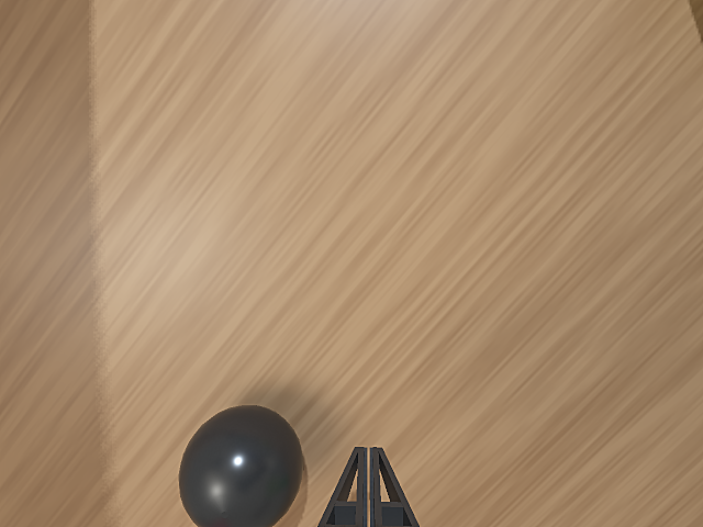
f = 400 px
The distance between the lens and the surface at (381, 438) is 192 millimeters.
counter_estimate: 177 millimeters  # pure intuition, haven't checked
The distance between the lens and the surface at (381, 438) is 192 millimeters.
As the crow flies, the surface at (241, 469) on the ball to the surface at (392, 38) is 174 millimeters.
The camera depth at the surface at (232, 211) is 174 millimeters.
